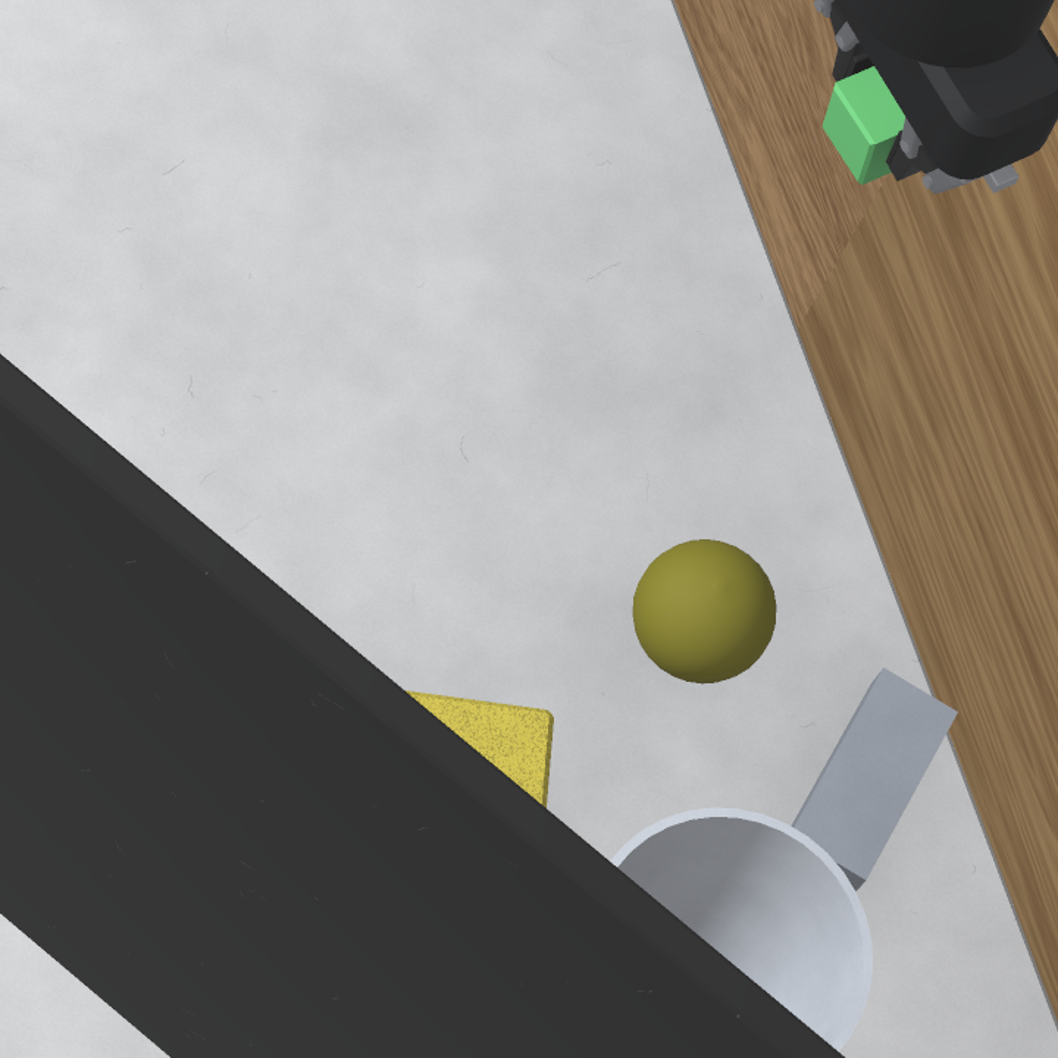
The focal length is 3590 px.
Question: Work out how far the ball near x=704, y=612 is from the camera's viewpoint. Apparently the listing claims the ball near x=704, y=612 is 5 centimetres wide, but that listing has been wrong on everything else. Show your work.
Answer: Actual span ≈ 4.8 cm
Endpoints: (654, 661), (755, 560)
Apparent span = sqrt((755 - 654)^2 + (661 - 560)^2) = 143 px
Depth = focal length * actual span / apparent span = 3590 * 4.8 / 143 = 120.5 cm
